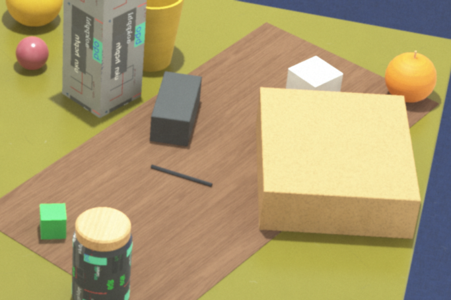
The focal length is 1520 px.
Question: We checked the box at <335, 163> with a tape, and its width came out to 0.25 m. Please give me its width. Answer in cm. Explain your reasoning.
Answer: Physical size = 25.0 cm, as given
So the width is 25.0 cm.
